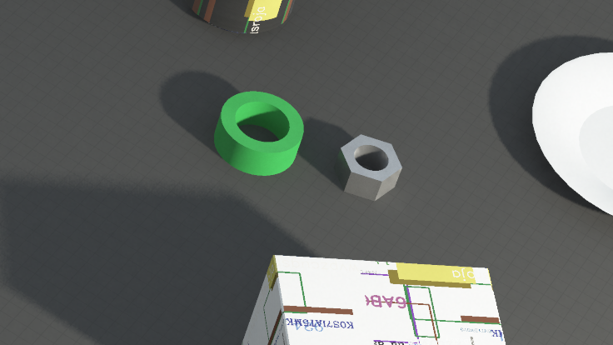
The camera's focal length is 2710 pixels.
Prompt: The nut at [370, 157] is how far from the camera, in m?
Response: 1.56 m.

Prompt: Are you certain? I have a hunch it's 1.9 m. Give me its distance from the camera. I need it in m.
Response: 1.56 m.

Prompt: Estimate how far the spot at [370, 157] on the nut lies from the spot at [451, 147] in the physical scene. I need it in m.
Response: 0.06 m.

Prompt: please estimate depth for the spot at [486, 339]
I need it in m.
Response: 1.39 m.

